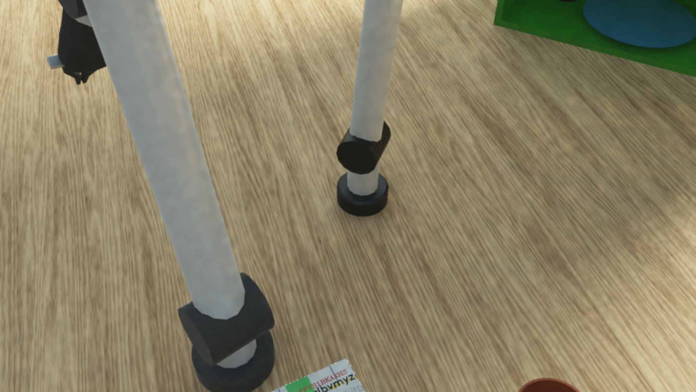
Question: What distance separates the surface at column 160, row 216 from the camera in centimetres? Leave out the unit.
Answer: 109.7

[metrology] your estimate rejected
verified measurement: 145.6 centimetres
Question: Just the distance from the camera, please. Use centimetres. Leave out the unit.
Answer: 145.6

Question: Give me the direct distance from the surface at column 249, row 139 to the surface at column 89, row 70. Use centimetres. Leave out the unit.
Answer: 59.6

